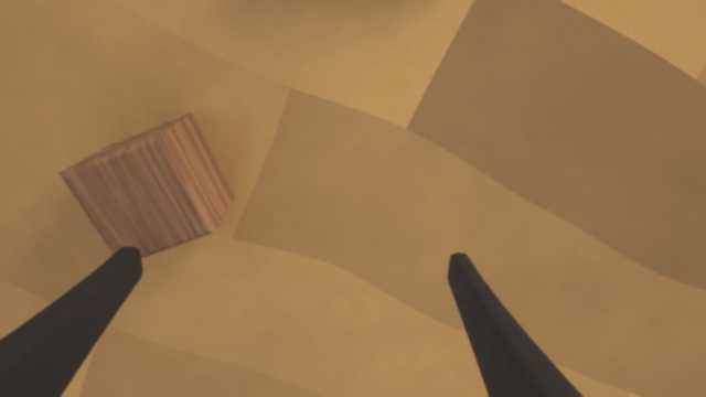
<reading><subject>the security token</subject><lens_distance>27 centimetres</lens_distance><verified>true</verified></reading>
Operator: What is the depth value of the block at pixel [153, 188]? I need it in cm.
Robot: 11.4 centimetres.
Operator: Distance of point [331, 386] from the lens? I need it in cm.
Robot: 17.8 centimetres.
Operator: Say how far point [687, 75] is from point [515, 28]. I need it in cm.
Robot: 5.6 centimetres.
